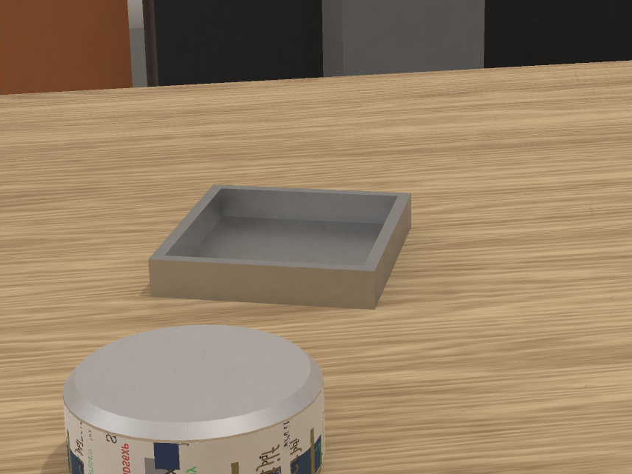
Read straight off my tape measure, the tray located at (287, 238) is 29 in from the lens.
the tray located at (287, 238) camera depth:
29 in
